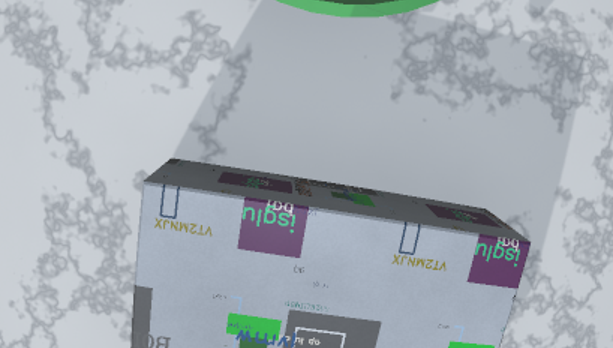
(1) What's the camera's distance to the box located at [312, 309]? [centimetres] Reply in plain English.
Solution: That's 16.8 cm.
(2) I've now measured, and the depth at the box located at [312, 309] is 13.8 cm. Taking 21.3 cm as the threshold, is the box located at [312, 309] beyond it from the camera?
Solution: No
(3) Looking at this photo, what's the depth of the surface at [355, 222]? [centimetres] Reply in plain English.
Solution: That's 13.4 cm.
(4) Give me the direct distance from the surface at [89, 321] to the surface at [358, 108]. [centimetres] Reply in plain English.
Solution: I get 11.3 cm.
